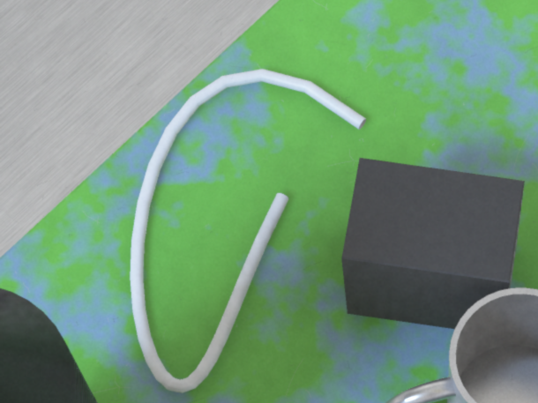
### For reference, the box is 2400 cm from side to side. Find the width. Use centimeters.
That 2400 cm doesn't fit this picture. I'd estimate 8.1 cm.

